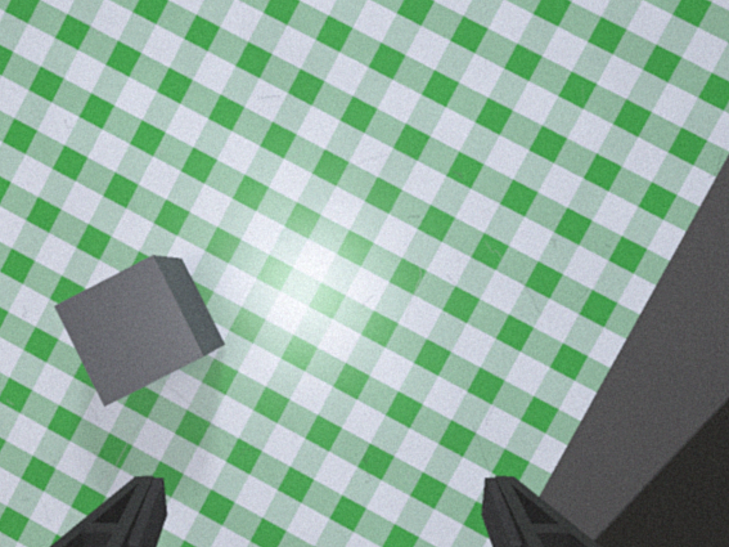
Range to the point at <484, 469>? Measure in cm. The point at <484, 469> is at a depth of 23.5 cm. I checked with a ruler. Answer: 23.5
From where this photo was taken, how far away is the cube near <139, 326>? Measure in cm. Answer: 19.6
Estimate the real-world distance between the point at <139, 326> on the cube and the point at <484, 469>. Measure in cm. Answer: 13.3
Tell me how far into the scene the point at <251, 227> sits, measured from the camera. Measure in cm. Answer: 23.3
